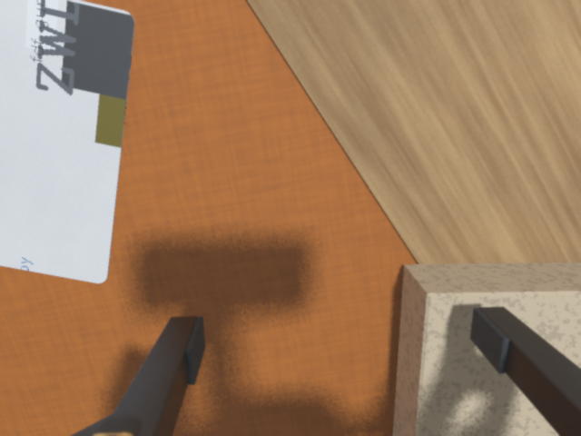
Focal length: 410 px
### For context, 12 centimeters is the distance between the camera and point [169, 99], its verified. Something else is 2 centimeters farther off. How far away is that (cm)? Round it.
14 centimeters

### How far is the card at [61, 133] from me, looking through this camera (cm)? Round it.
approx. 12 centimeters

